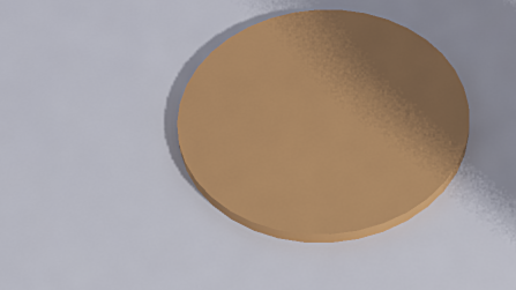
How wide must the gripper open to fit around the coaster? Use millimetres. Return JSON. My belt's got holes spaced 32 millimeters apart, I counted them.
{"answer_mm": 85}
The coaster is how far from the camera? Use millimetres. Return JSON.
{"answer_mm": 441}
